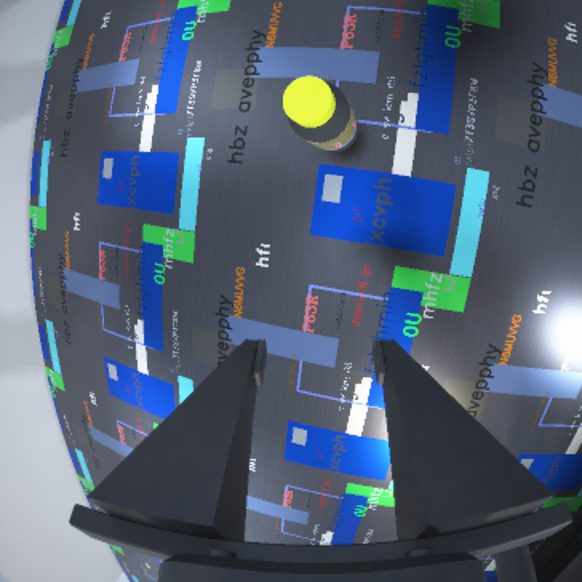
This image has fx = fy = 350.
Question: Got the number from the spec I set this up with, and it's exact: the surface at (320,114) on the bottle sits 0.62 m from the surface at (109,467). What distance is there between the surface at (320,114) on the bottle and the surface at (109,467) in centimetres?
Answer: 62 cm.

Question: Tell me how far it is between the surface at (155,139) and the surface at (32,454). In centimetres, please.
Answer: 65.9 cm.

